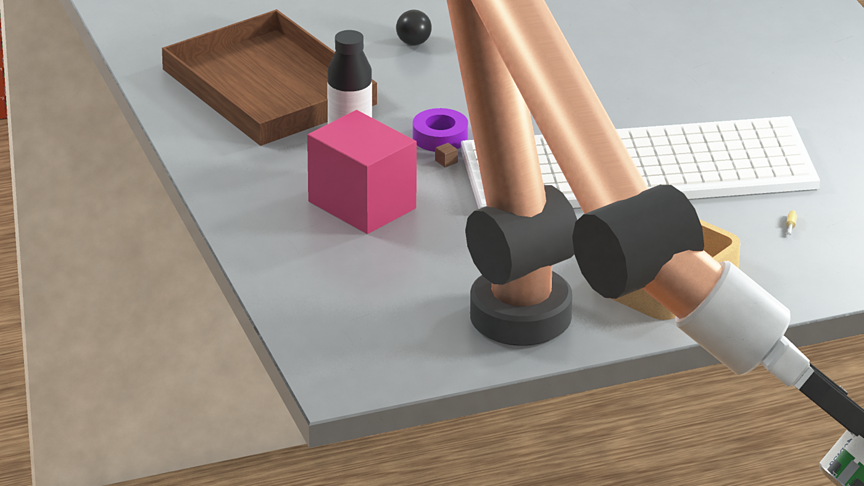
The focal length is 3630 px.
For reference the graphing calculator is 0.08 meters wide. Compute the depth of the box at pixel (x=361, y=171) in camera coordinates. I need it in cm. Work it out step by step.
Physical span ≈ 11.2 cm
Edges: (308, 172), (416, 172)
Span in the image = 416 - 308 = 108 px
Depth = focal length × physical span / span in the image = 3630 × 11.2 / 108 = 376.4 cm
